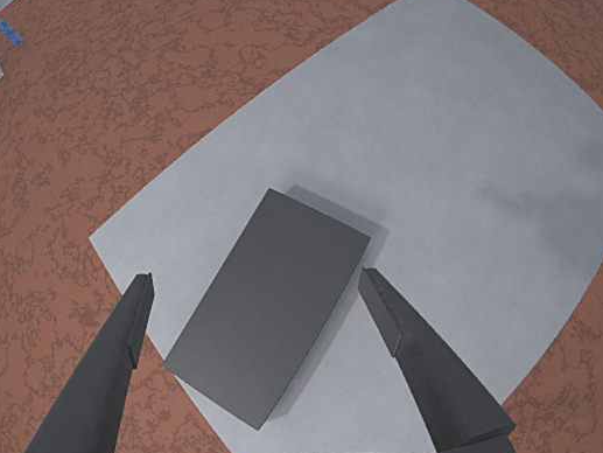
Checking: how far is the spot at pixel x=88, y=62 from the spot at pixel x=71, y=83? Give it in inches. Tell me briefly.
Roughly 7.2 inches in a straight line.
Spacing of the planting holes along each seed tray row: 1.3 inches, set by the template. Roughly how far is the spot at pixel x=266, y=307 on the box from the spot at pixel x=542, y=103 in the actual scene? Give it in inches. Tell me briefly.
It's about 22.2 inches.
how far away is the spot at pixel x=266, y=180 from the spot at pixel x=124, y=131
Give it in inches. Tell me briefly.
Close to 59.3 inches.
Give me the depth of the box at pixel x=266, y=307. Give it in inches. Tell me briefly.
15.1 inches.
